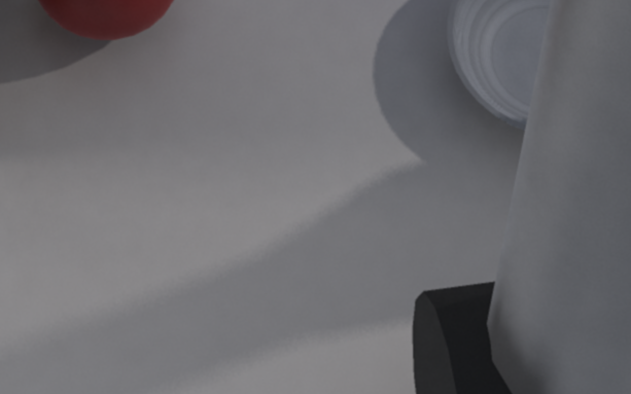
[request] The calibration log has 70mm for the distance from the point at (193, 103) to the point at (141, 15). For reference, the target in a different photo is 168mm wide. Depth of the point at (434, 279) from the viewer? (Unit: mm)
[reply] 1288
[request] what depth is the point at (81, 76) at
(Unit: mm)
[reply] 1329
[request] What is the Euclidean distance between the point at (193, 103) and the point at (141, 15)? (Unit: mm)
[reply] 70
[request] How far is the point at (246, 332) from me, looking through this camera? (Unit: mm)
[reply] 1267
